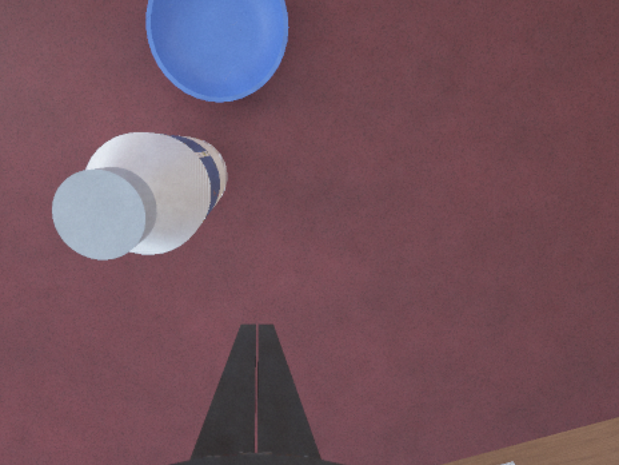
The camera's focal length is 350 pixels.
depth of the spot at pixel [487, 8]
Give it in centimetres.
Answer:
25.1 cm
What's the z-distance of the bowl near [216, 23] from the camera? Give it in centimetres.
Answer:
22.2 cm
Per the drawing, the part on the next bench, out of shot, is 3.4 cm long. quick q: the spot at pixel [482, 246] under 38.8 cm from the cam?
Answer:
yes
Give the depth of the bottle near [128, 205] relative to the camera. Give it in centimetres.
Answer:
10.4 cm
